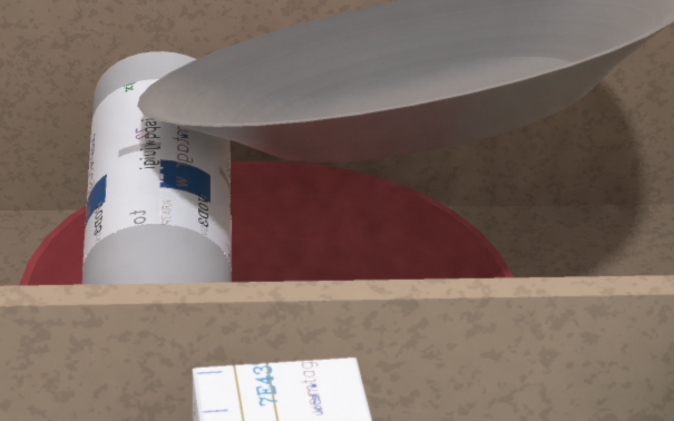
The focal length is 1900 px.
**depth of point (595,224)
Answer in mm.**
808 mm.

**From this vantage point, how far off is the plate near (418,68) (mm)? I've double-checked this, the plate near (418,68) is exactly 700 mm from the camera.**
700 mm.

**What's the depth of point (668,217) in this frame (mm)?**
814 mm.

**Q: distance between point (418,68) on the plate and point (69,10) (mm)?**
144 mm.

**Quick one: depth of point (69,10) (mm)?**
748 mm.

